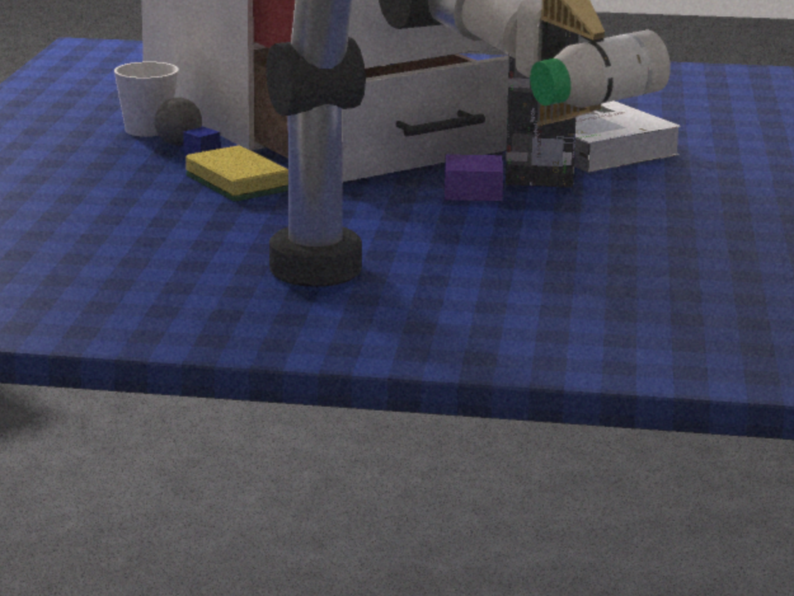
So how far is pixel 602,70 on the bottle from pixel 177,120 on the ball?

about 1 m

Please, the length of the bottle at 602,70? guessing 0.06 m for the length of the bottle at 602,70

about 0.1 m

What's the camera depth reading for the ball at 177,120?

about 2.16 m

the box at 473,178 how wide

about 0.06 m

